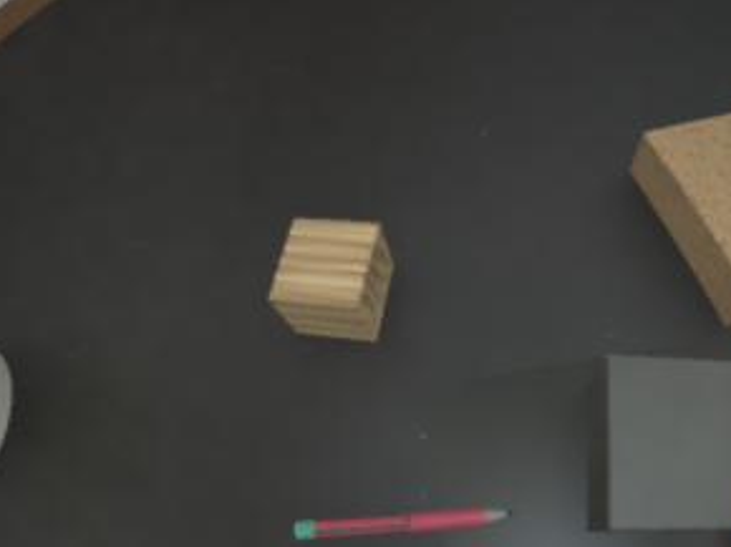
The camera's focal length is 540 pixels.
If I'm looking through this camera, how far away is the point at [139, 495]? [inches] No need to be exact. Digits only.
10
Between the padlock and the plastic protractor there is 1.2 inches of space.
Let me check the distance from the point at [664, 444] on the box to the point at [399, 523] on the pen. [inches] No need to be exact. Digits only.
5
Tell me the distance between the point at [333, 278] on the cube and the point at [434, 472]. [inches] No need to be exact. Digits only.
4
